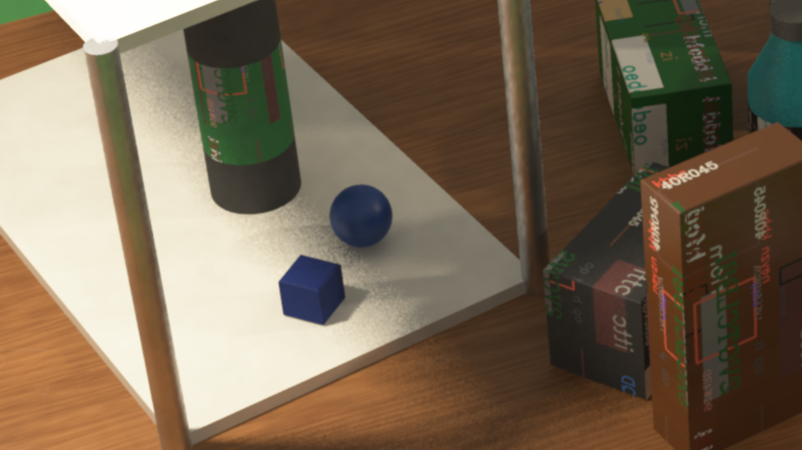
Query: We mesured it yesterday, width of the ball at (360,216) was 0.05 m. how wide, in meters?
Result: 0.05 m
